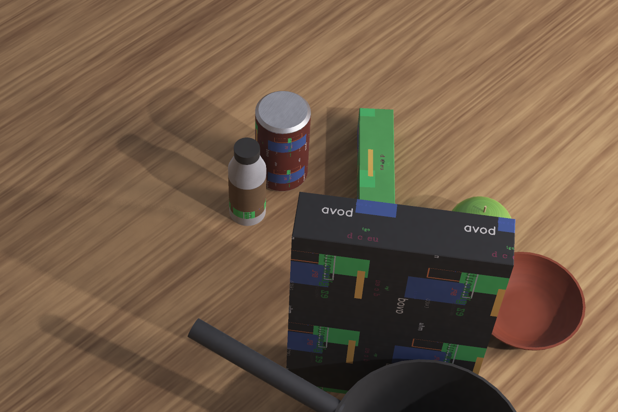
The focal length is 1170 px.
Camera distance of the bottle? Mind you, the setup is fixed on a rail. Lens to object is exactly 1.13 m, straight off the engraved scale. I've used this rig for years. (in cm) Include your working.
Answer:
Depth ~ 113.0 cm (from the question)
Answer: 113.0 cm
